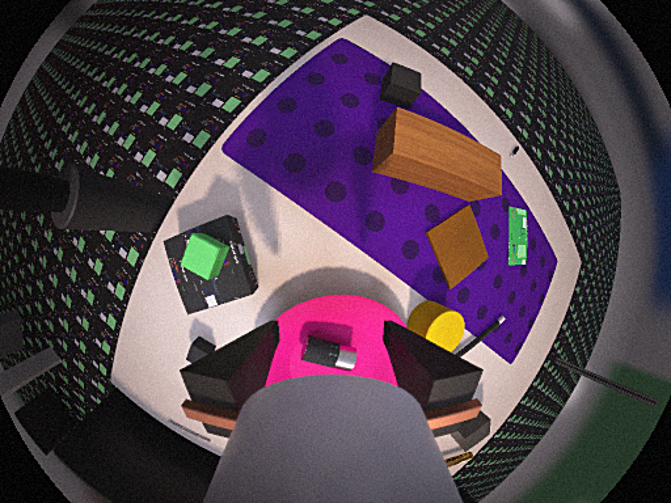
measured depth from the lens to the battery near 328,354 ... 0.195 m
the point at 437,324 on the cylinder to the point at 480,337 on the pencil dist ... 0.126 m
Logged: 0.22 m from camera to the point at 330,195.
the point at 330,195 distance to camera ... 0.22 m
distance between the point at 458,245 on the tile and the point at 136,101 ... 1.531 m
